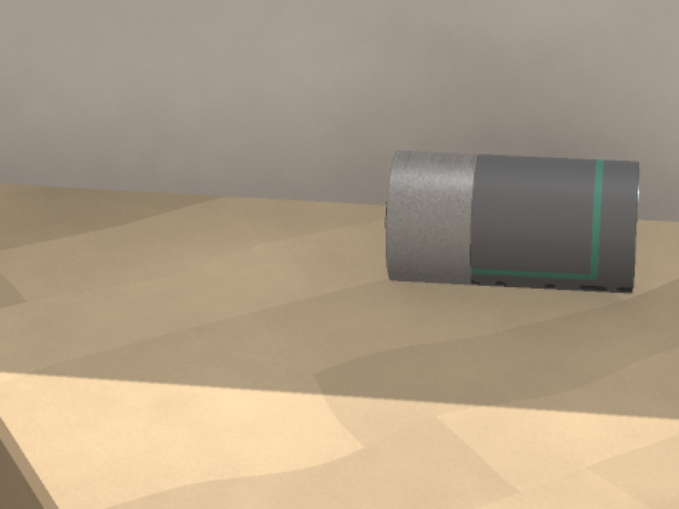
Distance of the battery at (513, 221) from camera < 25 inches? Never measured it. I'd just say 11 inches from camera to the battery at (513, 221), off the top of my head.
Yes

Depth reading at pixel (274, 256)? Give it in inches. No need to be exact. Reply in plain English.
20 inches.

